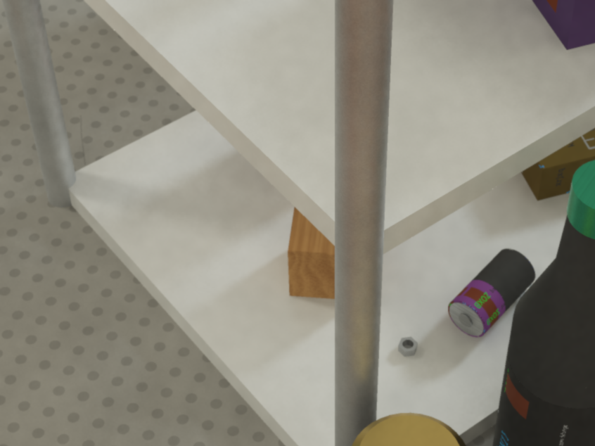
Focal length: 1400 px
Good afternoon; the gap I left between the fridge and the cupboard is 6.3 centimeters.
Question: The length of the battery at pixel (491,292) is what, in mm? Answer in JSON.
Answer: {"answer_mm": 56}

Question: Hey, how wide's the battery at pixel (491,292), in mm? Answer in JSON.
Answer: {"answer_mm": 25}

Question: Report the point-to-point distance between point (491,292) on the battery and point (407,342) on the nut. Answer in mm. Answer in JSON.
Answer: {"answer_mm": 55}

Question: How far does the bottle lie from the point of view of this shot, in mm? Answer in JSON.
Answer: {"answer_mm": 617}

